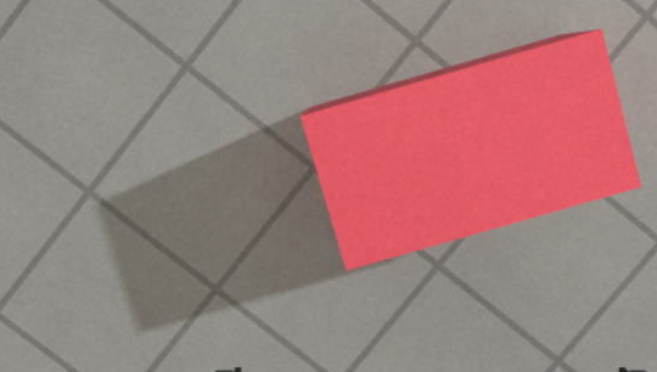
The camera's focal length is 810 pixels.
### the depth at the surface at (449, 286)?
14.6 cm

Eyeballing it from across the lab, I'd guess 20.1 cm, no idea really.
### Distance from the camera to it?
14.6 cm

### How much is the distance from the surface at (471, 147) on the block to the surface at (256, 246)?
4.6 cm

